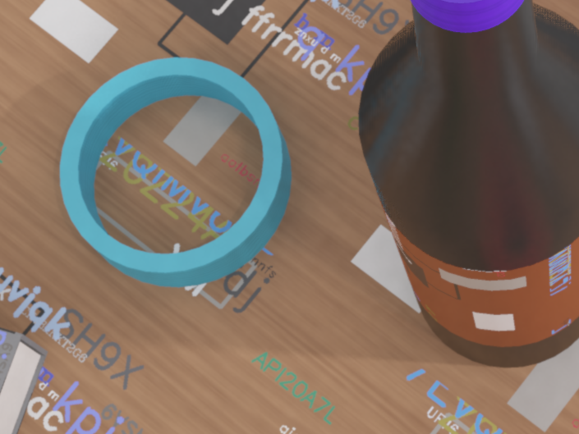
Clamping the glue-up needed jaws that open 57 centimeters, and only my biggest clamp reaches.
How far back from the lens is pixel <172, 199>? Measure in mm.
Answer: 691
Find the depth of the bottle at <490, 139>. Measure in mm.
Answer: 440
